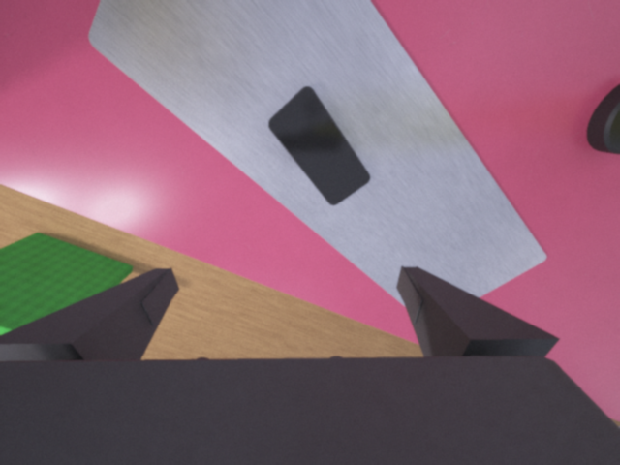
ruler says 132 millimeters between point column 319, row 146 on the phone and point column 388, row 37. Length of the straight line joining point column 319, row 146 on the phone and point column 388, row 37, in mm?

132 millimeters

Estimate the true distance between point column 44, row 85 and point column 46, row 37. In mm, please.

52 millimeters

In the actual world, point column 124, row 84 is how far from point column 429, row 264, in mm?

497 millimeters

